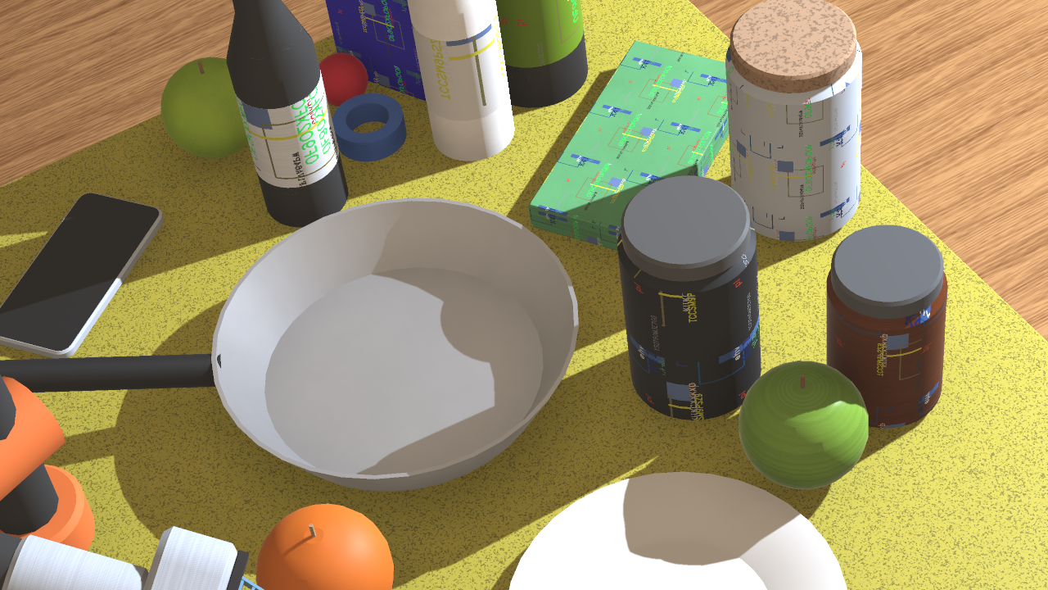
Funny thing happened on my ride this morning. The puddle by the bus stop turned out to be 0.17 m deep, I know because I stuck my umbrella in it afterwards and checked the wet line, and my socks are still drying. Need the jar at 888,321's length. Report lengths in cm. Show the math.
Distance ≈ 134.1 cm
Edges: (886, 224), (886, 428)
Apparent span = 428 - 224 = 204 px
Focal length ≈ 2180 px
Real span = distance × apparent span / focal length = 134.1 × 204 / 2180 = 12.5 cm
